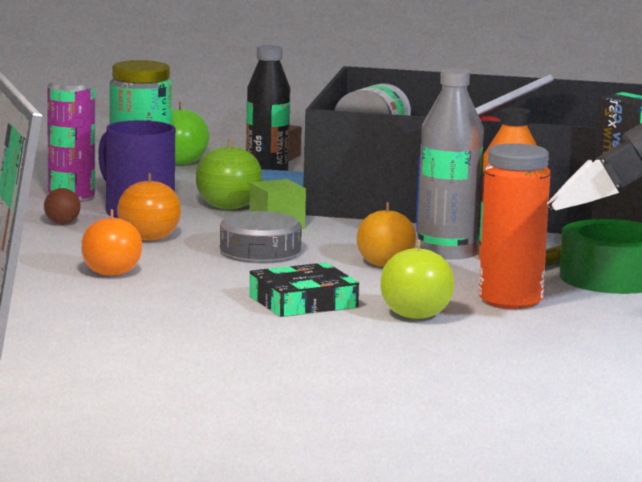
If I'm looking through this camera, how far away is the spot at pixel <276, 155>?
roughly 2.62 m
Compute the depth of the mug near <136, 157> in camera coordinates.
roughly 2.43 m
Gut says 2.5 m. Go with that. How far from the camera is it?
roughly 2.43 m
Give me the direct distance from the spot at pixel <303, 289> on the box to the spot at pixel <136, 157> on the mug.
roughly 0.38 m
